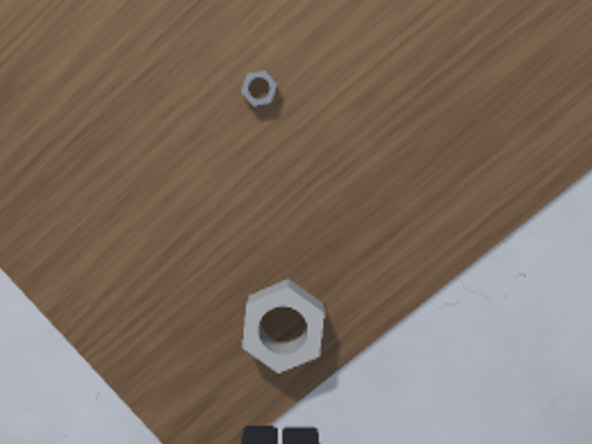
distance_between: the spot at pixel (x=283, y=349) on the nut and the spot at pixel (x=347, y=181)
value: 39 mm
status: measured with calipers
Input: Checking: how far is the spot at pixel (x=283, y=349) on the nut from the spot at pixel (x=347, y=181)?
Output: 39 mm
